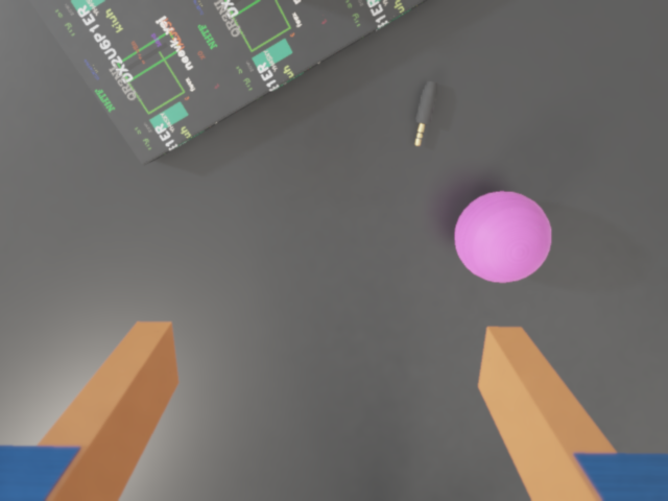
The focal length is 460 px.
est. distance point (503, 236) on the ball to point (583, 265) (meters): 0.107
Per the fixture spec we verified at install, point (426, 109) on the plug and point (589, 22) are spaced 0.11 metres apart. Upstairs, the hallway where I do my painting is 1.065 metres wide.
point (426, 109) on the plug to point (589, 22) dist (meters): 0.11
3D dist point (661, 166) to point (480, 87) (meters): 0.138
